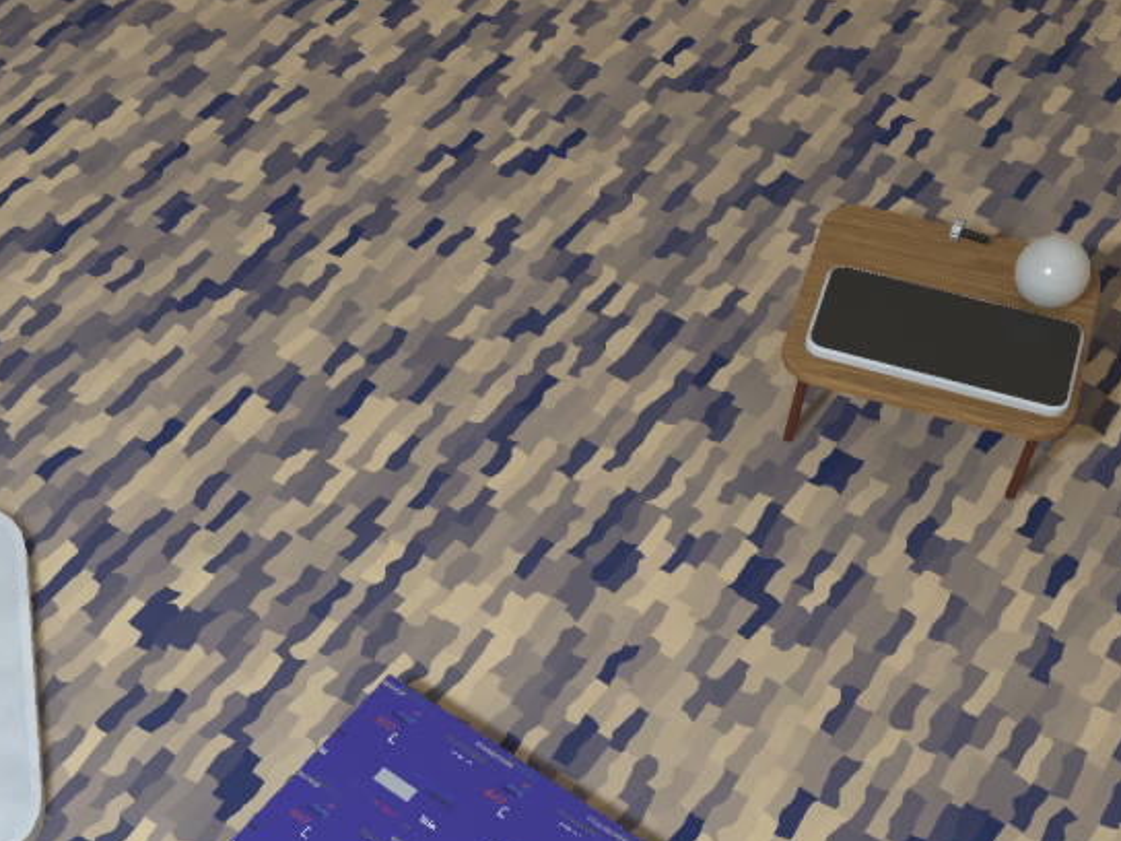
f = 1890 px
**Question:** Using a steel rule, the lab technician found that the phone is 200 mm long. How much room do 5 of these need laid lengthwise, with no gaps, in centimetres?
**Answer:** 100 centimeters

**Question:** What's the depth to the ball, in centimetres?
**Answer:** 145.9 centimeters

